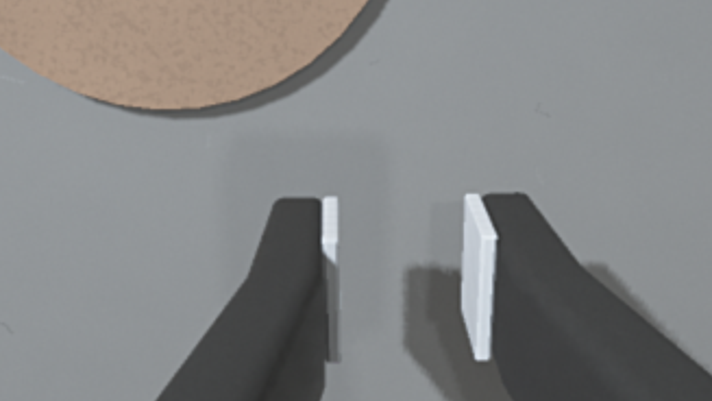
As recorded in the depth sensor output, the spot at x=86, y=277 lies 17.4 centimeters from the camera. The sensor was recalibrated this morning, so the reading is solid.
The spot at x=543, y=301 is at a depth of 10.1 centimeters.
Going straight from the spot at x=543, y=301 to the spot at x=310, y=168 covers 7.5 centimeters.
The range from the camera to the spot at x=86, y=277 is 17.4 centimeters.
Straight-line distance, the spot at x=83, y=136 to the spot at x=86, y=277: 3.4 centimeters.
